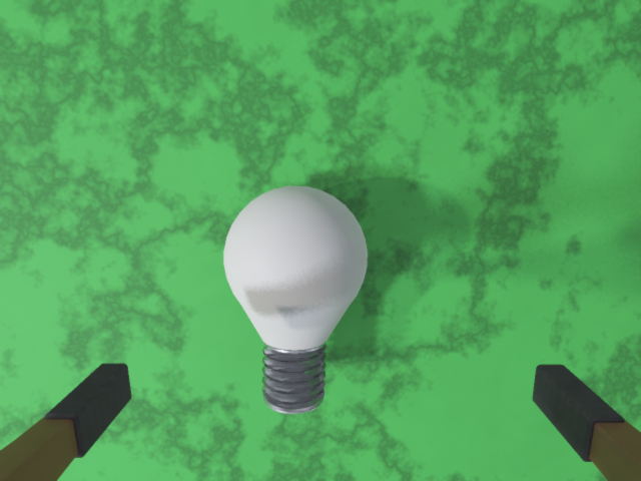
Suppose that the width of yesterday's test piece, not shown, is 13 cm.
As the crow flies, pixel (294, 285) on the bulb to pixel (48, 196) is 12.3 cm.
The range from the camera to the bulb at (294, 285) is 12.2 cm.
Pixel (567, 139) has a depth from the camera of 17.9 cm.
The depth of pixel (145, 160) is 16.6 cm.
